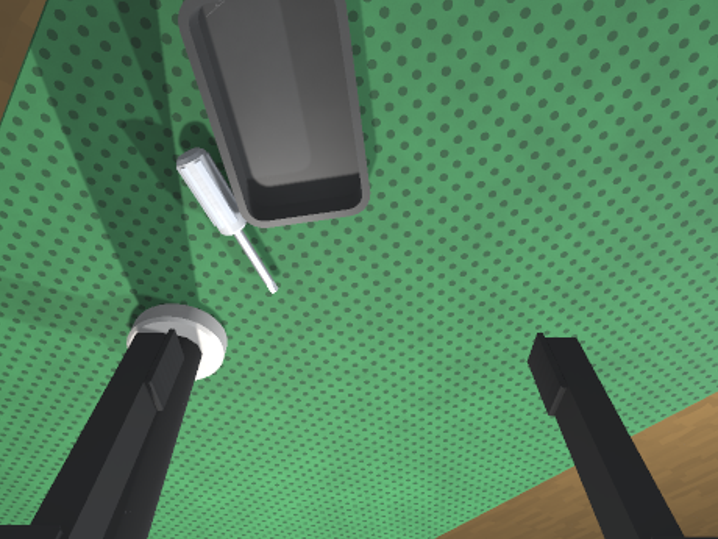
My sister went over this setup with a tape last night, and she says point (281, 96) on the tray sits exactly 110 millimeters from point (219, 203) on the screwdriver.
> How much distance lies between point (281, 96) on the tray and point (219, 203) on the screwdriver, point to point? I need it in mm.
110 millimeters
